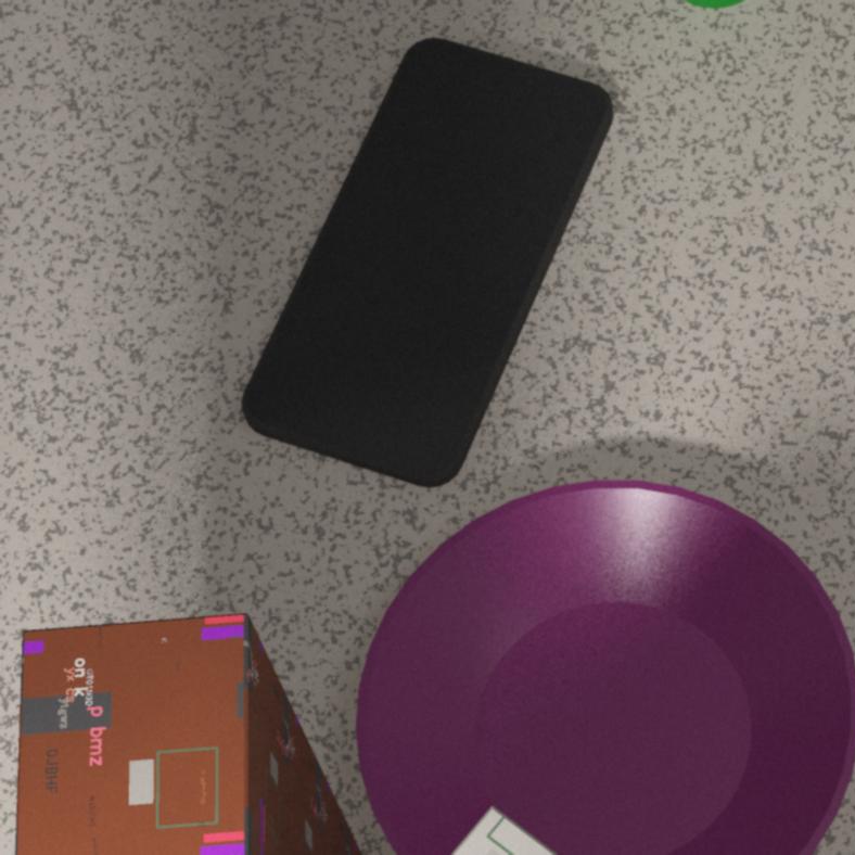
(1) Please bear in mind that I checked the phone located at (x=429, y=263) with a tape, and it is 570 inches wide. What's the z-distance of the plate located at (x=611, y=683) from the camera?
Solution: 36.3 inches.
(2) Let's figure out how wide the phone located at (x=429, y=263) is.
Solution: It looks closer to 3 inches, so I'd double-check that 570 inches.
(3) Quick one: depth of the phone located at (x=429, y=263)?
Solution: 38.6 inches.
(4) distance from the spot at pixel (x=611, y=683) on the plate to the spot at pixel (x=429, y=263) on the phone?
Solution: 6.3 inches.
